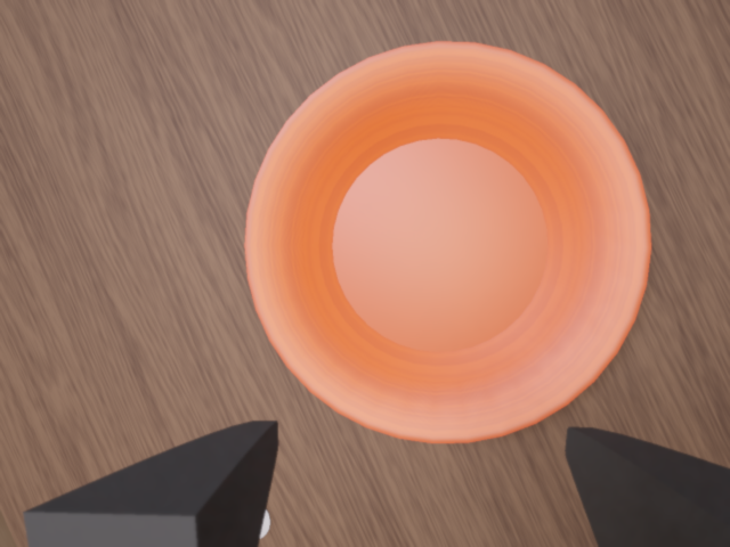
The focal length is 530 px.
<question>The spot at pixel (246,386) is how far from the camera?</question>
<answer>around 30.3 cm</answer>
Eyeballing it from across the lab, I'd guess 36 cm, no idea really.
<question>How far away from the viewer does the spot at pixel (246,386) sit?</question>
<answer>around 30.3 cm</answer>
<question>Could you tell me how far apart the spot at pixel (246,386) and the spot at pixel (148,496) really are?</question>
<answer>around 24.3 cm</answer>
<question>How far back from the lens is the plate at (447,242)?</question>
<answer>around 27.6 cm</answer>
